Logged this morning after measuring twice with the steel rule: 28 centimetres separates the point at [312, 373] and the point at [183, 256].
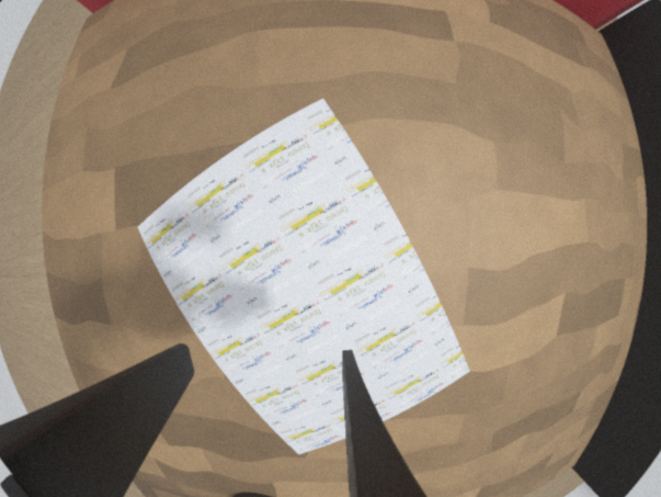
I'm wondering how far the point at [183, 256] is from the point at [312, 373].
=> 28 centimetres
